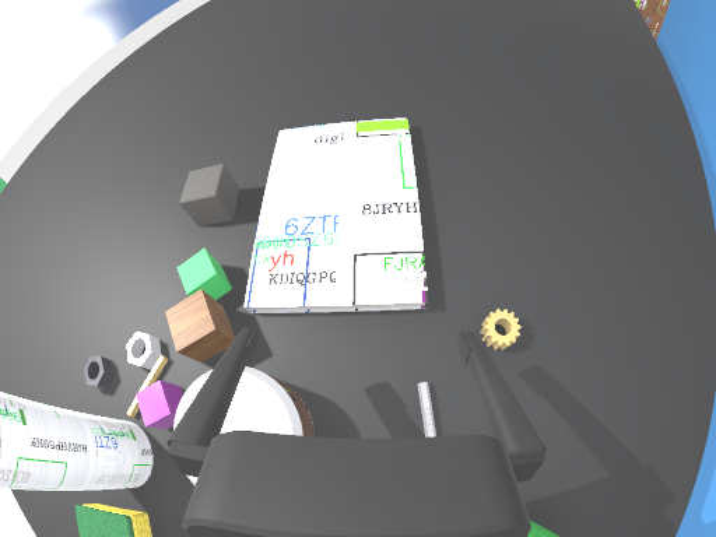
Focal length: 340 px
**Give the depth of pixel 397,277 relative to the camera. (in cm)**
21.9 cm

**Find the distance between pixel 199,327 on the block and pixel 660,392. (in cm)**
32.9 cm

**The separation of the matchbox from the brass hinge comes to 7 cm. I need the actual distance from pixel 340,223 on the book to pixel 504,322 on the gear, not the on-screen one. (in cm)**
13.4 cm

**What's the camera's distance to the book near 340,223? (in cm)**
24.4 cm

